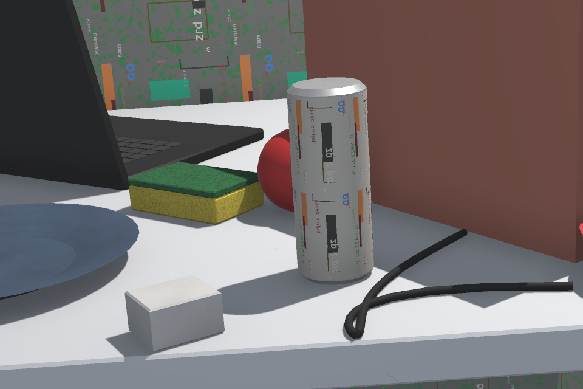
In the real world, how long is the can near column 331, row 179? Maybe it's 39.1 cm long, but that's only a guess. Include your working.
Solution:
Depth ≈ 66.6 cm
Opposite edges: (325, 78), (337, 284)
Size in the image = √((337 - 325)² + (284 - 78)²) = 206 px
Focal length ≈ 990 px
Real size = depth · size in the image / focal length = 66.6 · 206 / 990 = 13.9 cm
